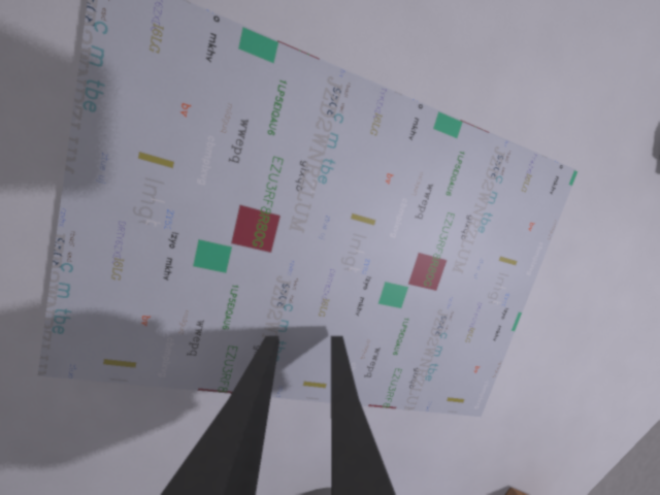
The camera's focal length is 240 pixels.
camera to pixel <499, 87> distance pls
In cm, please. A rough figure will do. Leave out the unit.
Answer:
11
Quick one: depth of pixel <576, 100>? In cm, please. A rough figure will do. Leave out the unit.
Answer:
12
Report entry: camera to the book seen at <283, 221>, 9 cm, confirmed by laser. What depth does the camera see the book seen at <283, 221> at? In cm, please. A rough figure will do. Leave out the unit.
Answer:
9
